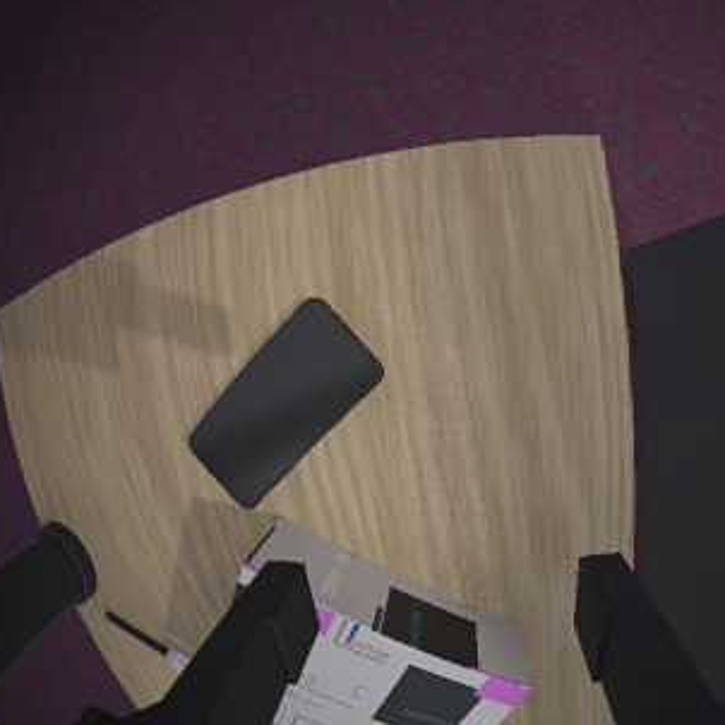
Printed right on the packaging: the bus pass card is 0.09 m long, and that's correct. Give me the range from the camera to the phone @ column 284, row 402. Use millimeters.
294
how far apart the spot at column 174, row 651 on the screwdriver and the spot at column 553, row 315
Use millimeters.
444
